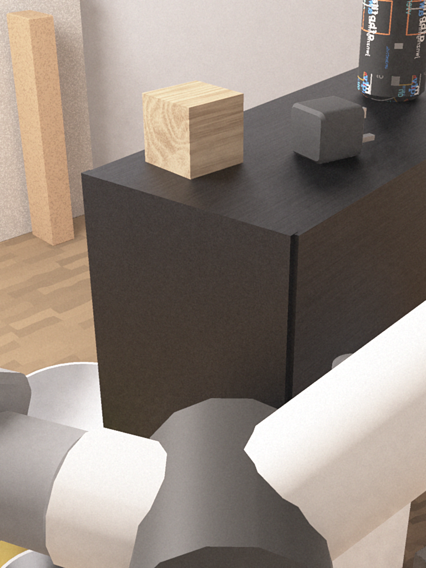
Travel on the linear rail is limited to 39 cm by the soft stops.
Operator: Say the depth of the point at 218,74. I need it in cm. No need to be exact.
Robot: 326 cm
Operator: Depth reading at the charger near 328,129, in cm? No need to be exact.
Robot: 63 cm
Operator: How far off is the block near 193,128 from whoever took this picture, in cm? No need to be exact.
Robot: 61 cm
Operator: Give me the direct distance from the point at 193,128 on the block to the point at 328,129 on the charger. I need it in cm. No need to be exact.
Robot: 10 cm
